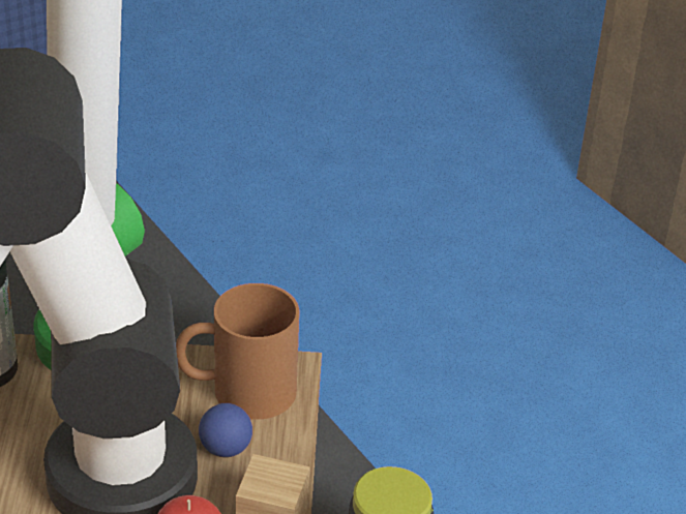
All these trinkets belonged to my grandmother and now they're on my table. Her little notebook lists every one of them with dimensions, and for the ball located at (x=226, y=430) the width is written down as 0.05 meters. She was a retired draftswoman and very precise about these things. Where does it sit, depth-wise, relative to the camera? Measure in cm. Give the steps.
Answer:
True span: about 5.0 cm (your figure)
Edges: (199, 430), (251, 430)
Span in pixels = 251 - 199 = 52 px
Focal length: about 1600 px
Depth = focal length * true span / span in pixels = 1600 * 5.0 / 52 = 153.8 cm
